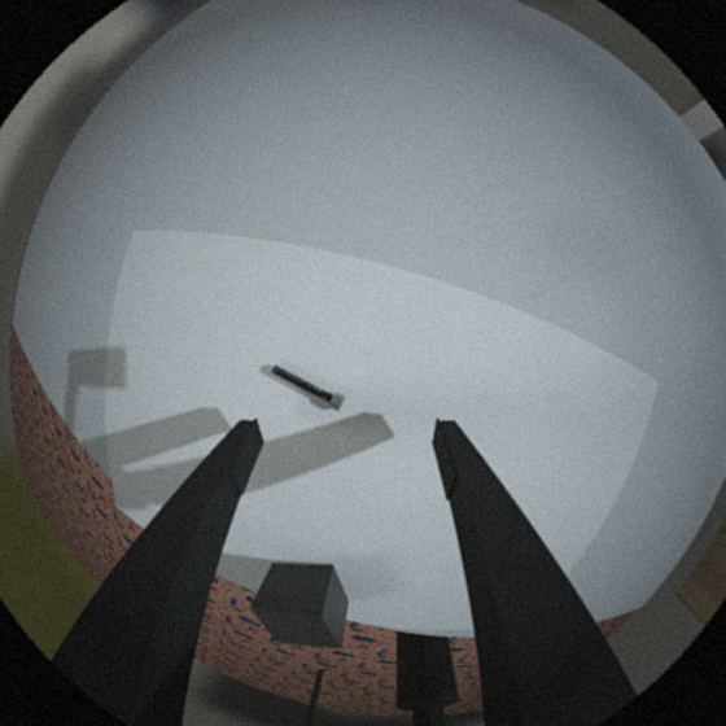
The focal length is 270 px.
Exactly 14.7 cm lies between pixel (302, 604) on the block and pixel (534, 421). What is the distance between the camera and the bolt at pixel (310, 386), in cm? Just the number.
11.1

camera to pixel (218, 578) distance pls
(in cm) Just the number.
101.3

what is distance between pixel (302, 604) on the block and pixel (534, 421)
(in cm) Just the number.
14.7

